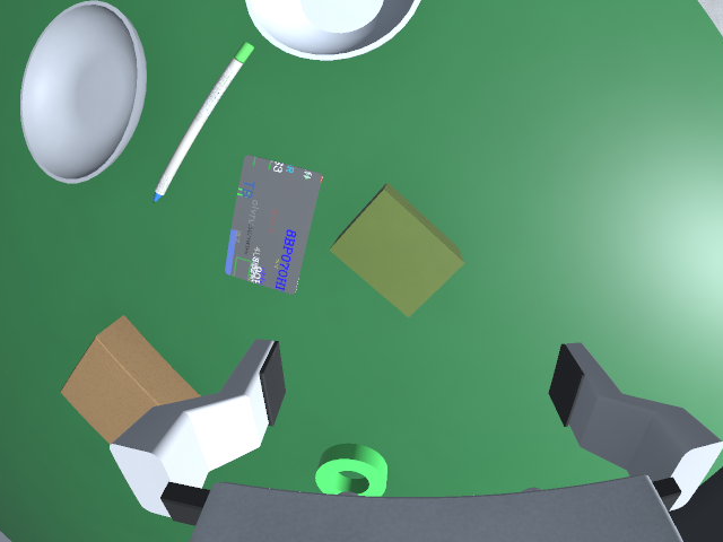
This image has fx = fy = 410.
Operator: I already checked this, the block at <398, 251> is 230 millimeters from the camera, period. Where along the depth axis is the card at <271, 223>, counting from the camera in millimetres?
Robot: 267
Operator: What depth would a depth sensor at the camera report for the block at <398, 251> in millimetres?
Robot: 230
